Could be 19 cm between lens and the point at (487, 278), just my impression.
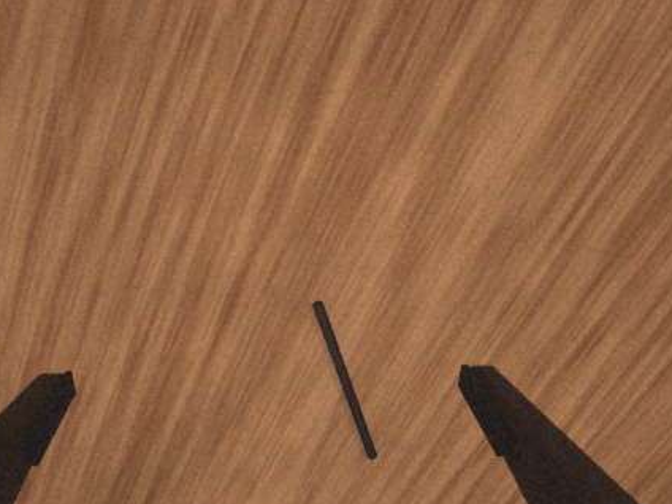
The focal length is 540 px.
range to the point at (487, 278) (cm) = 21
